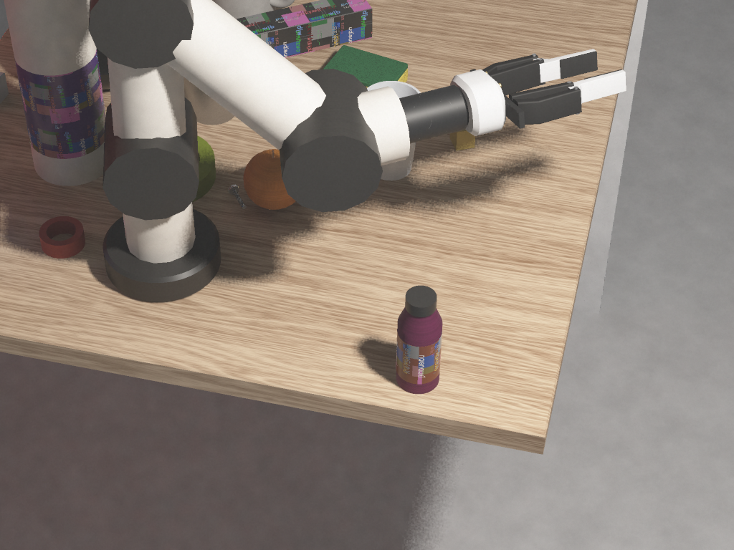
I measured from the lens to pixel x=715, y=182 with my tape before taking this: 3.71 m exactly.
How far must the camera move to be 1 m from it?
2.71 m.
